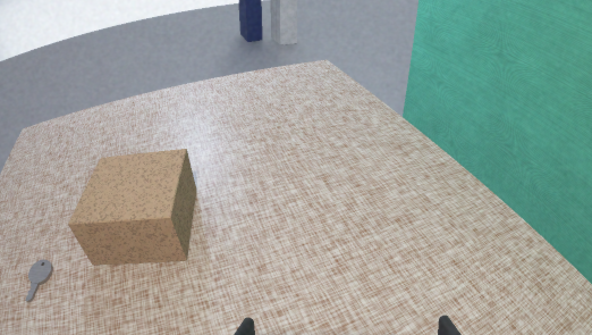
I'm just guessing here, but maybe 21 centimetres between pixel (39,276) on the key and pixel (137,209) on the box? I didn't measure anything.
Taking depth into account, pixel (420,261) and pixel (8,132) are 257 centimetres apart.
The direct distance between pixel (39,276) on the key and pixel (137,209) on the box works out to 12 centimetres.
